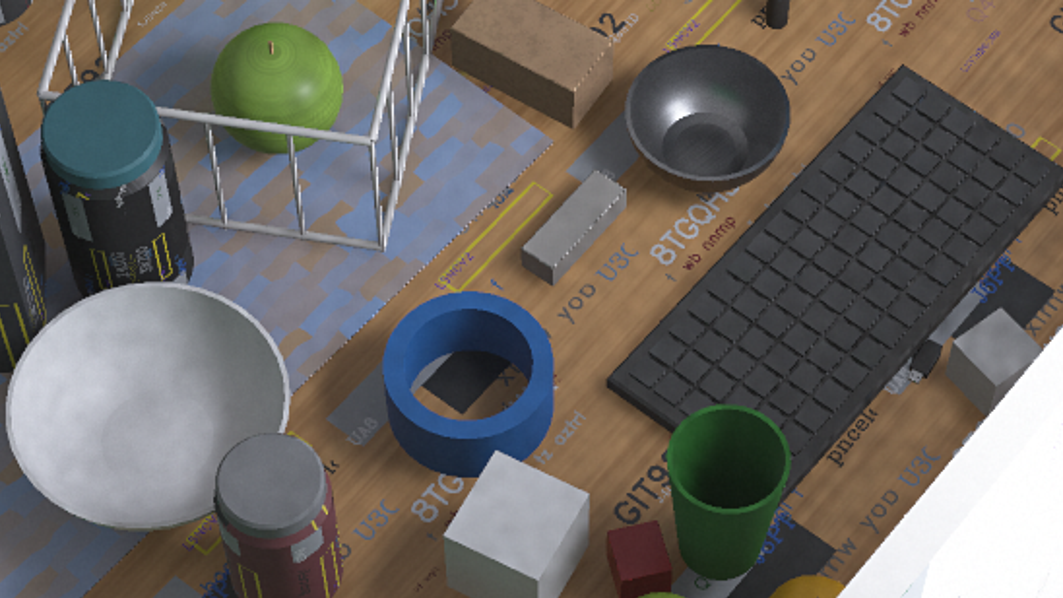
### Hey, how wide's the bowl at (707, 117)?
0.1 metres.

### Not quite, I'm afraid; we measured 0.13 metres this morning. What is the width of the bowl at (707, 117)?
0.13 metres.

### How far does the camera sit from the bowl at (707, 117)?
2.42 metres.

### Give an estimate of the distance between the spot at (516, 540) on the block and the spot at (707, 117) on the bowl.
0.47 metres.

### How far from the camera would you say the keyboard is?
2.34 metres.

